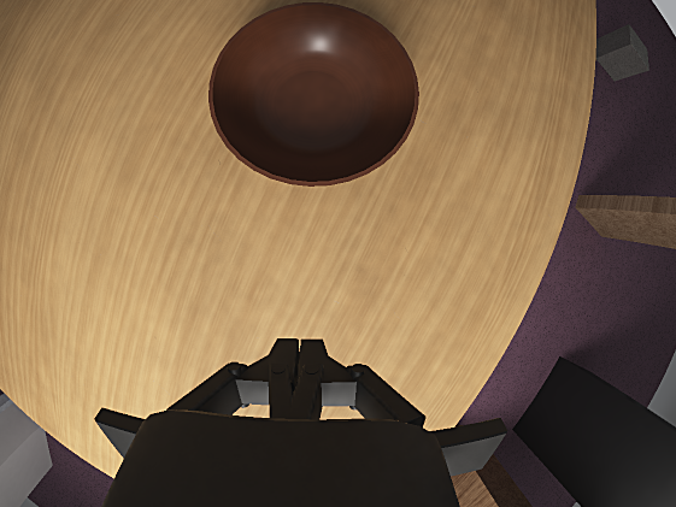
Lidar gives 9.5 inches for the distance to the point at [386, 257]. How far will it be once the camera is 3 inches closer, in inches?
It works out to 6.5 inches.
